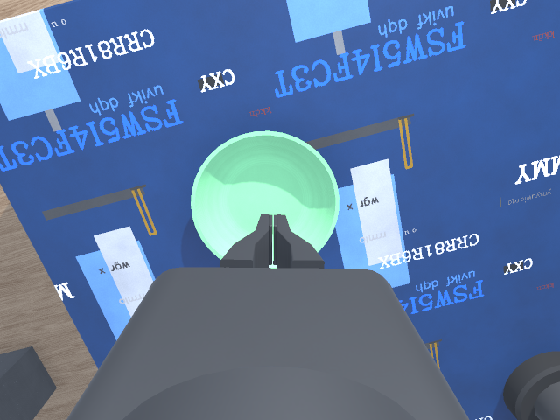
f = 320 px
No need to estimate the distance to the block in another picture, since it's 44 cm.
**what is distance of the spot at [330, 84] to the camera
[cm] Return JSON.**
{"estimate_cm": 24.4}

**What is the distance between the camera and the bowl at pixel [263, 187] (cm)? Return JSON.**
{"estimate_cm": 26.1}

